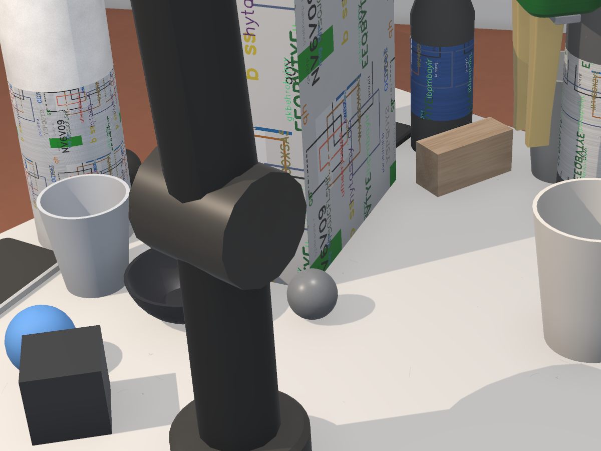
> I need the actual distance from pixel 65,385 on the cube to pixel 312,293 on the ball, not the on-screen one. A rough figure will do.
21 centimetres
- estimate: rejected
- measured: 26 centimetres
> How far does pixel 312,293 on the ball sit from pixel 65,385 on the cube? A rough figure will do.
26 centimetres
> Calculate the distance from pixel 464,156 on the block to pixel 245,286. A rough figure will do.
58 centimetres
